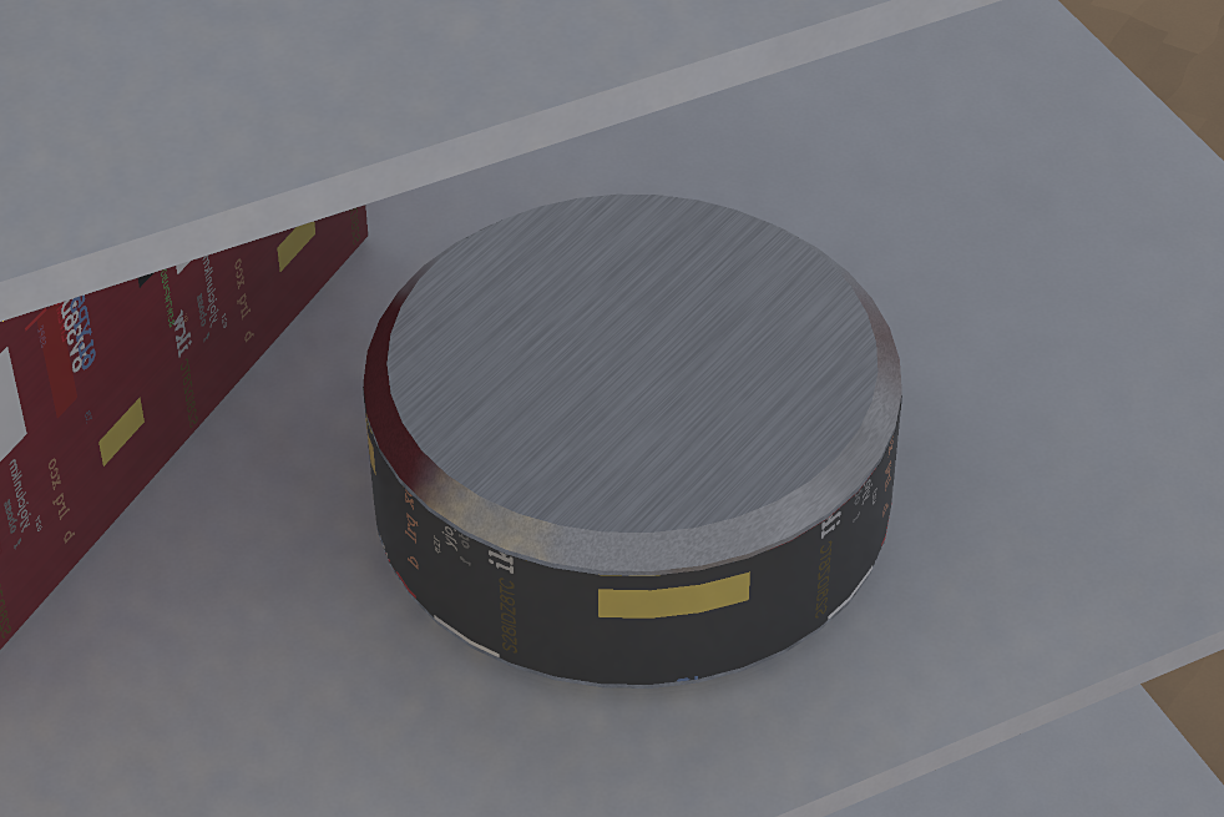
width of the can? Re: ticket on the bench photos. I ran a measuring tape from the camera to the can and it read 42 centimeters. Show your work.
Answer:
Depth = 42.0 cm, as given
Edge pixels: (368, 441), (896, 441)
Apparent size = 896 - 368 = 528 px
Focal length ≈ 2760 px
True size = depth * apparent size / focal length = 42.0 * 528 / 2760 = 8.0 cm
